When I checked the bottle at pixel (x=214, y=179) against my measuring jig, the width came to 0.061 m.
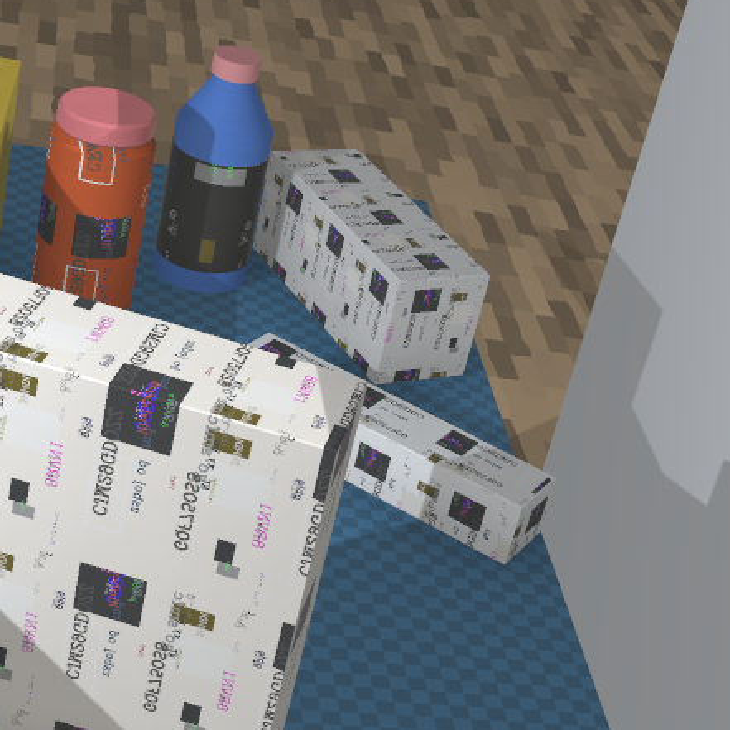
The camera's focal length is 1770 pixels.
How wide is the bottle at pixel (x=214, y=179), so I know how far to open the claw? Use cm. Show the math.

True size = 6.1 cm (given)
Answer: 6.1 cm
